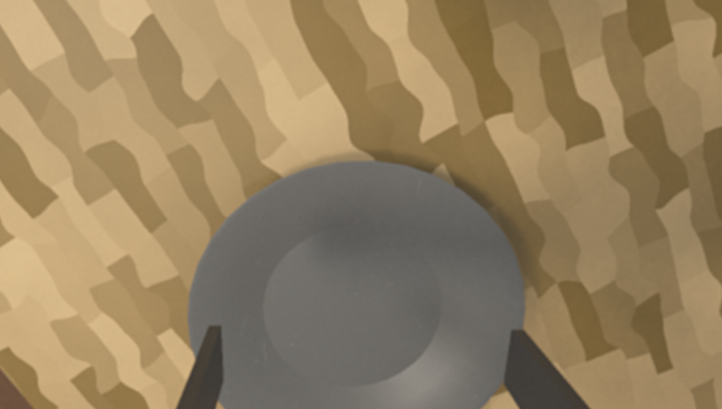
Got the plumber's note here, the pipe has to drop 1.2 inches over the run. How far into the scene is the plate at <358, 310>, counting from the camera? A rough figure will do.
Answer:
Depth: 11 inches.
